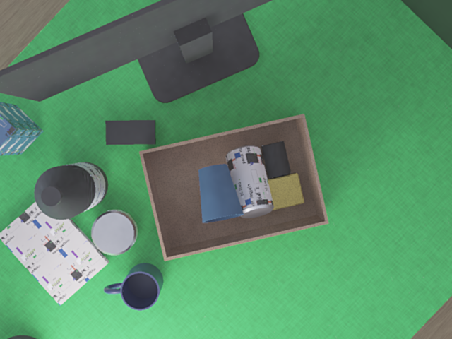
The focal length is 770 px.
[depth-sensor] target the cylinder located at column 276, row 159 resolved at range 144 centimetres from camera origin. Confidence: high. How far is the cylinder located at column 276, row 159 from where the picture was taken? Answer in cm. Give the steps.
Depth ≈ 144.0 cm (given)
There's nothing to calculate: the depth is 144.0 cm.
